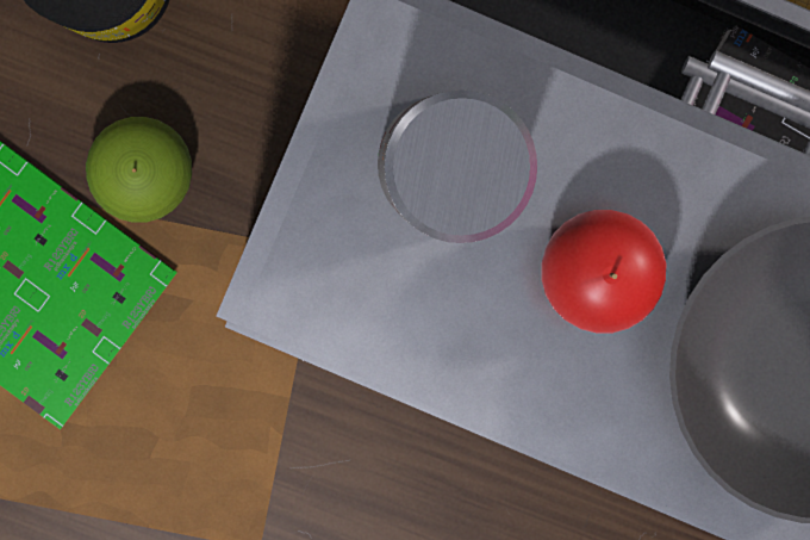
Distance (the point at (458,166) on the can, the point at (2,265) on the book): 60.2 cm
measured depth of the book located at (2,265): 151.7 cm
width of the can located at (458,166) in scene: 7.5 cm
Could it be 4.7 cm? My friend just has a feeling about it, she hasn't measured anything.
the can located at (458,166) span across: 7.5 cm
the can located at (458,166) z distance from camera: 99.4 cm
